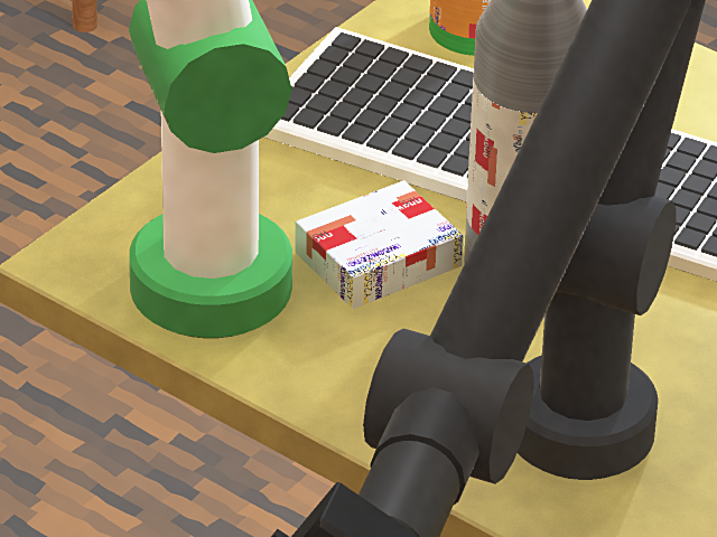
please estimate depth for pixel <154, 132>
3.71 m.
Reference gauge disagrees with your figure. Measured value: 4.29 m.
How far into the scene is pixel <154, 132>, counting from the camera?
4.29 m.
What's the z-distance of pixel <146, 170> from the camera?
2.7 m.
